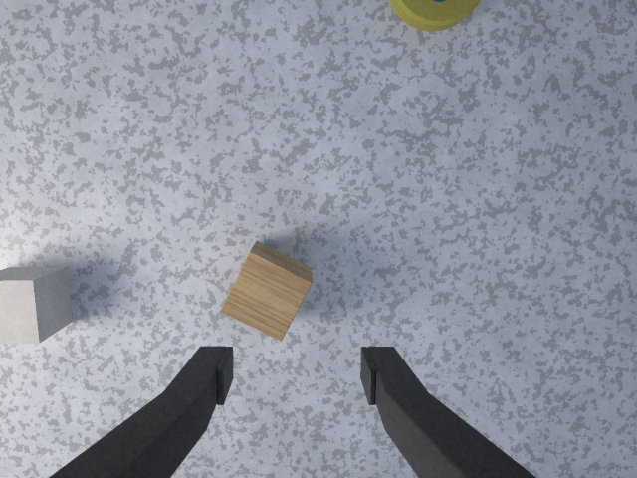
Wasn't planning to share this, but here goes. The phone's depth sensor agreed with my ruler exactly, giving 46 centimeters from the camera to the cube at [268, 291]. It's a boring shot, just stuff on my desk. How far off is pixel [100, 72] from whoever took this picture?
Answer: 48.9 centimeters
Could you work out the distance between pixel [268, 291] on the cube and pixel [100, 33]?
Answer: 34.1 centimeters
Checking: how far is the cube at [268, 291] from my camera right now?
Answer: 46 centimeters
